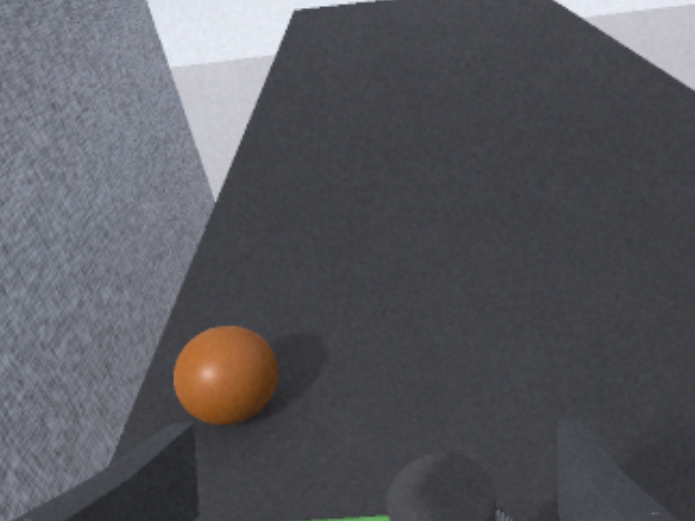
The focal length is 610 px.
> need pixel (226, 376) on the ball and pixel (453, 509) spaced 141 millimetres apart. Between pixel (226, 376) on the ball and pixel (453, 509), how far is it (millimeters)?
It comes to 207 millimetres.
